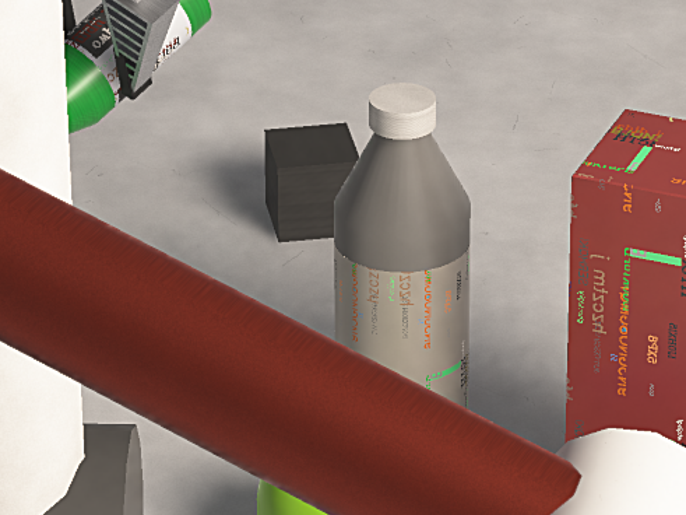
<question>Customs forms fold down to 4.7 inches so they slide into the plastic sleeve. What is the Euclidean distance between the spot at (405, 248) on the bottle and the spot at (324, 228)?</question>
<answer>~9.9 inches</answer>
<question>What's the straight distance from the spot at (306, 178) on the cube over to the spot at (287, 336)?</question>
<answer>~36.1 inches</answer>
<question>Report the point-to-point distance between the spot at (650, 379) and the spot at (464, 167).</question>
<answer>~15.4 inches</answer>
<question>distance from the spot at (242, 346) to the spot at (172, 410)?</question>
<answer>~1.1 inches</answer>
